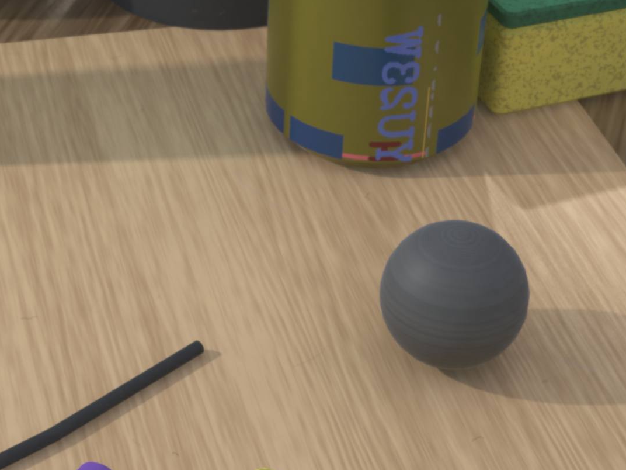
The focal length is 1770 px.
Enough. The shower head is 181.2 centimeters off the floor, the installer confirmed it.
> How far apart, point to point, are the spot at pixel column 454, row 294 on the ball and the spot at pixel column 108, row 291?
10.5 centimeters
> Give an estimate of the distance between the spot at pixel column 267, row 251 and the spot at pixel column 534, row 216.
8.4 centimeters
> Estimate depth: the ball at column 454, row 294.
45 centimeters
